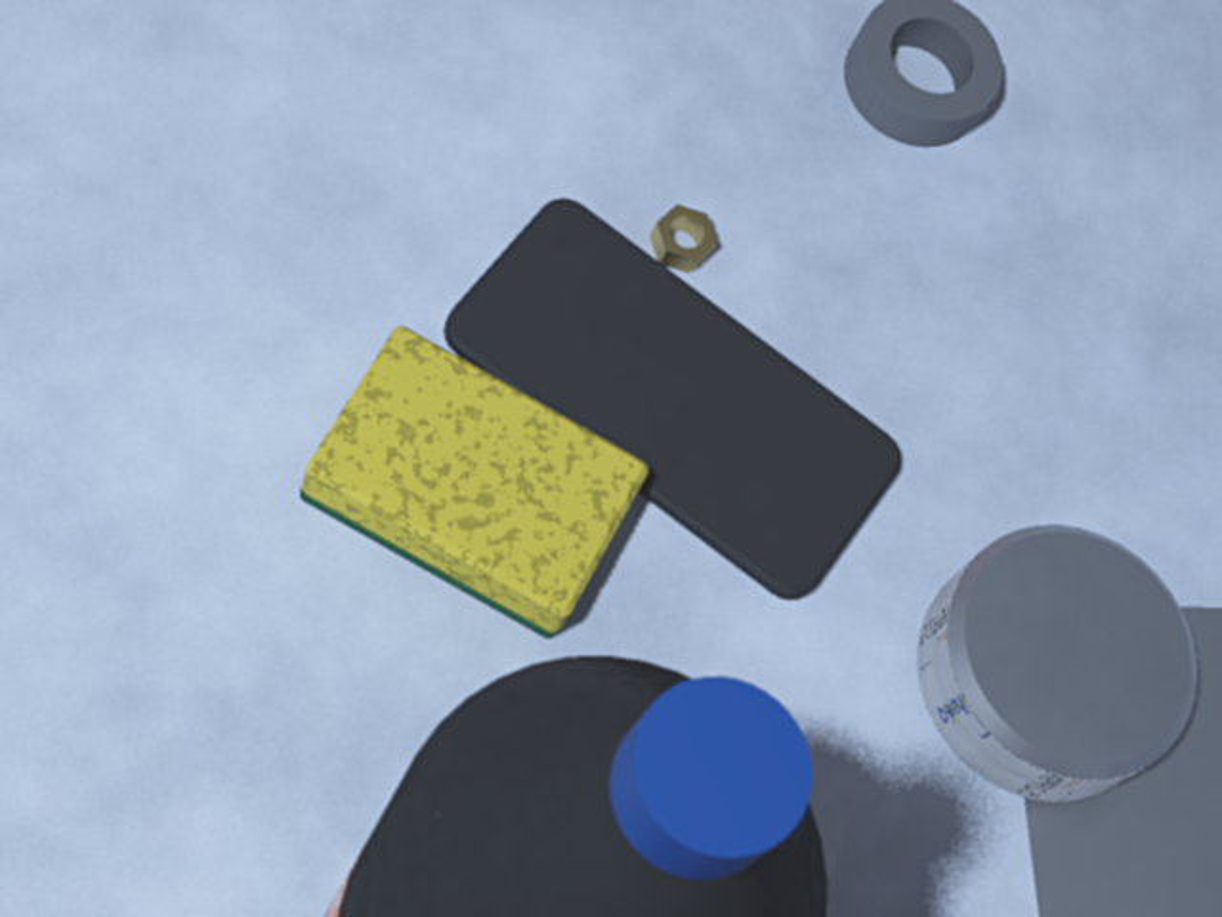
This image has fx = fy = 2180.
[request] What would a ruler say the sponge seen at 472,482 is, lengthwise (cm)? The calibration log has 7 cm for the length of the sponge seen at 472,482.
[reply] 7 cm.
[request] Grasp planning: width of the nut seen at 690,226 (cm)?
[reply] 1.8 cm wide.
